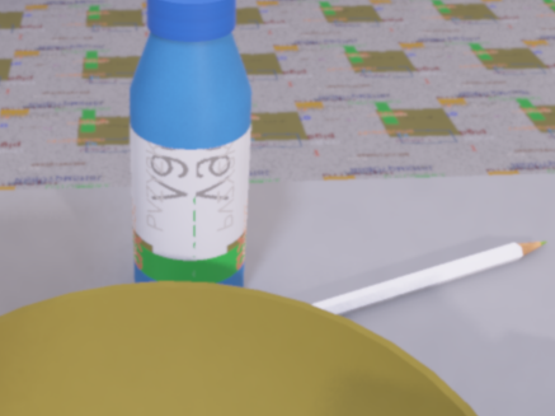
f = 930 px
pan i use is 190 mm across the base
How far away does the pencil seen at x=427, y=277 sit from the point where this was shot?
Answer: About 373 mm
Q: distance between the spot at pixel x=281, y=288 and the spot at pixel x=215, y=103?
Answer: About 94 mm
